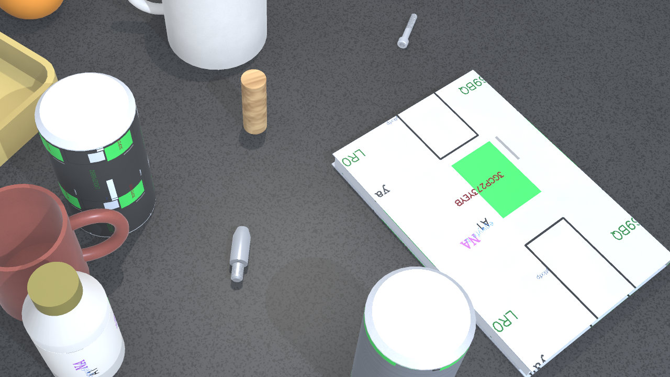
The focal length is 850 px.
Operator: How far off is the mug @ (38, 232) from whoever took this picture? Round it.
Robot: around 62 cm
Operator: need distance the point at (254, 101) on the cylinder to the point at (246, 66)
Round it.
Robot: around 9 cm
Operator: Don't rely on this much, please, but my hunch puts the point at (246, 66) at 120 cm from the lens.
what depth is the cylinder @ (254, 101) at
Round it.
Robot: around 67 cm
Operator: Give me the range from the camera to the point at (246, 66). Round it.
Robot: around 75 cm
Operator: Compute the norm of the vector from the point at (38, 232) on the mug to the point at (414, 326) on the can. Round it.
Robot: around 30 cm
